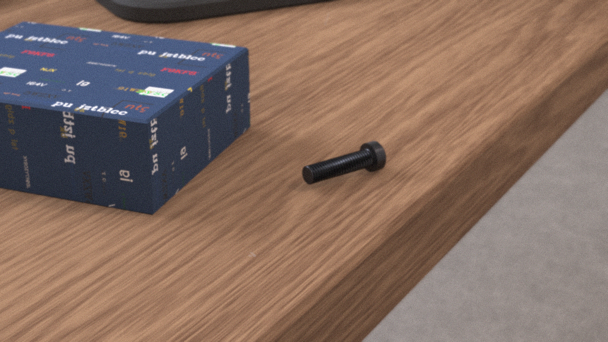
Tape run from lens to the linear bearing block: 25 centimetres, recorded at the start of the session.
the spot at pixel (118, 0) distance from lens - 47.7 centimetres
